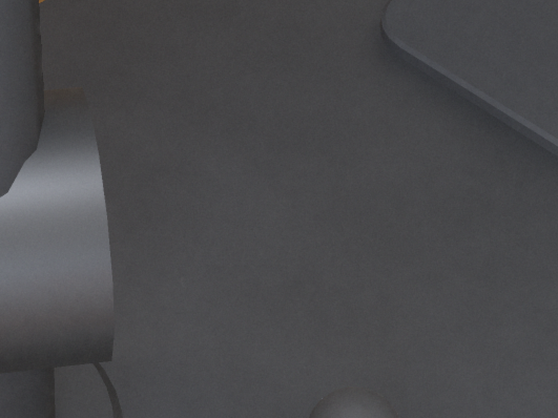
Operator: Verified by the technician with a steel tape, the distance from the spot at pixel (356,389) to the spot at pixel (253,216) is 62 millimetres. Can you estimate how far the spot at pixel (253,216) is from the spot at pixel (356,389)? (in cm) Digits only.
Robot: 6.2
